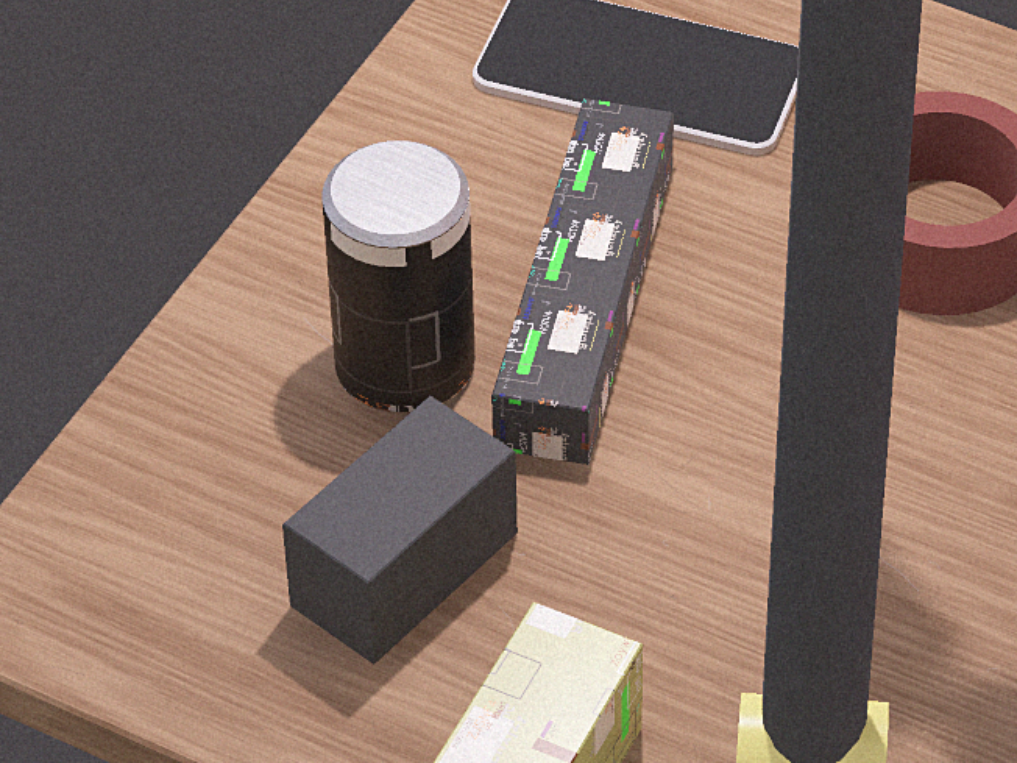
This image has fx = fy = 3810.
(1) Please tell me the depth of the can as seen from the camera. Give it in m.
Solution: It's 1.7 m away.
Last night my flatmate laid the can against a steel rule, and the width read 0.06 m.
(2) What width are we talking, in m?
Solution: 0.06 m wide.
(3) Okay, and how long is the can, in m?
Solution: 0.12 m end to end.
